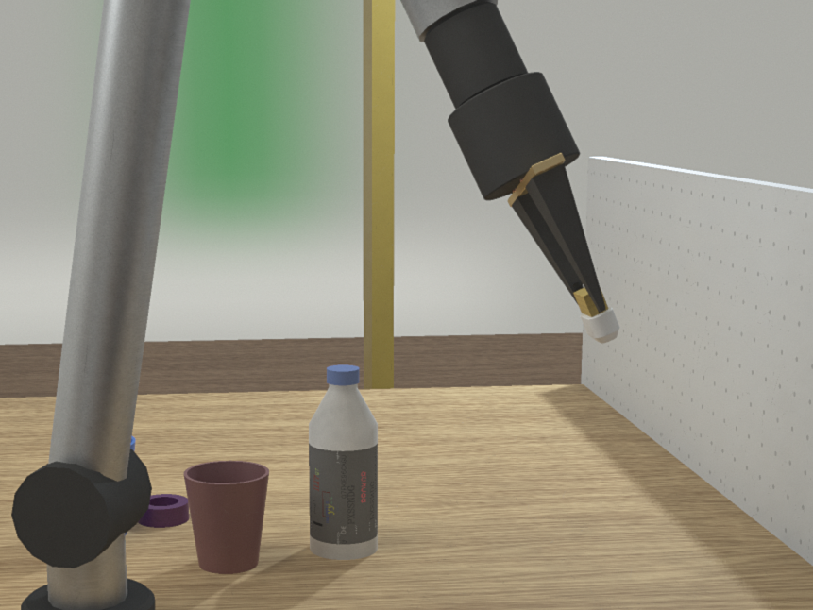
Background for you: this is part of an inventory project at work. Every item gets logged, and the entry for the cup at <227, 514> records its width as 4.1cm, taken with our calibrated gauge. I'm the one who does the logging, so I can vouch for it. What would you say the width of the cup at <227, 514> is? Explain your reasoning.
Physical span = 4.1 cm, as given
No estimate is needed, so the answer is 4.1 cm.
